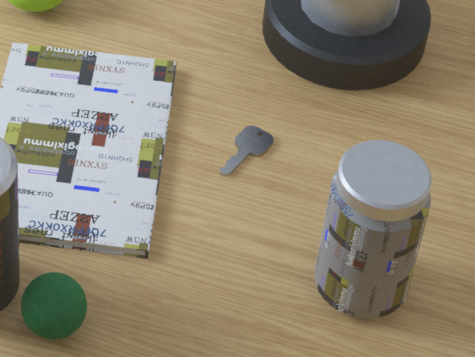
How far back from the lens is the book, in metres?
Estimated at 1.093 meters.
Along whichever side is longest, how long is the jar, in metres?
Roughly 0.122 meters at its longest.
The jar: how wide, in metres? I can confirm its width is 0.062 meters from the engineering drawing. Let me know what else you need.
0.062 meters wide.
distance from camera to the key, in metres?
1.109 meters.
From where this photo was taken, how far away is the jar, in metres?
Depth: 0.936 meters.
